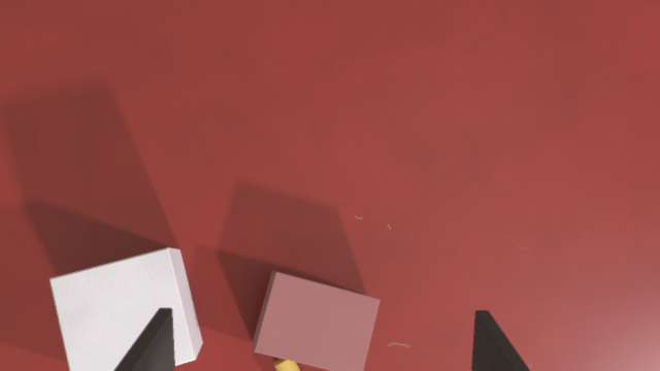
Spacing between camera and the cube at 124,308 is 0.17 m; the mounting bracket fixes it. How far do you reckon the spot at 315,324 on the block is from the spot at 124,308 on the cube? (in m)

about 0.065 m

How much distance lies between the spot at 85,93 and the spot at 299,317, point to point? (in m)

about 0.121 m

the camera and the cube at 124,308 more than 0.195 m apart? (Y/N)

N

